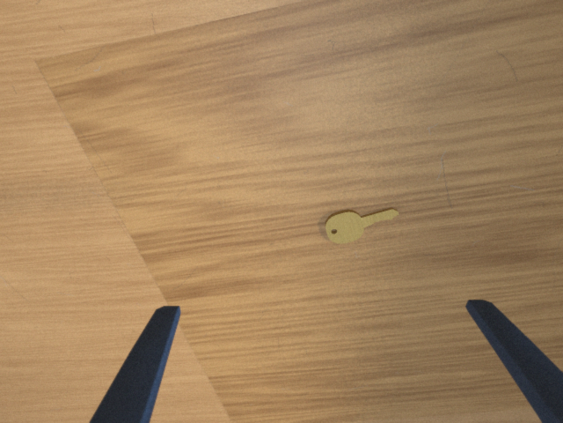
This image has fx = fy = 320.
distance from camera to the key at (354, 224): 8.2in.
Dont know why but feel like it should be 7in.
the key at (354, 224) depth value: 8.2in.
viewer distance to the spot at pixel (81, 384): 12.6in.
